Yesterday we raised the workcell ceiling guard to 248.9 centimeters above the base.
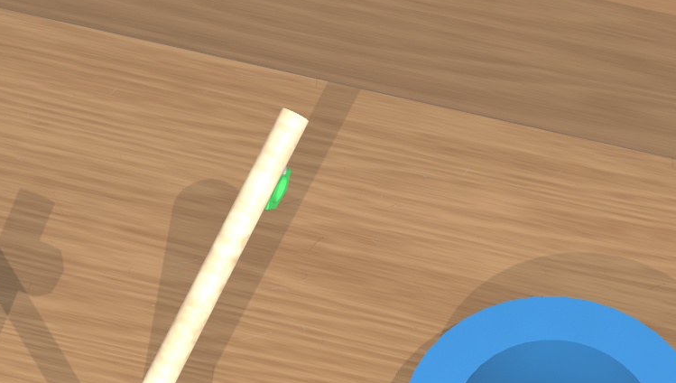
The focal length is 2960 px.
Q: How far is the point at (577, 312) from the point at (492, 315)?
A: Close to 3.2 centimeters.
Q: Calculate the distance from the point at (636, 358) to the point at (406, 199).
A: It comes to 14.1 centimeters.
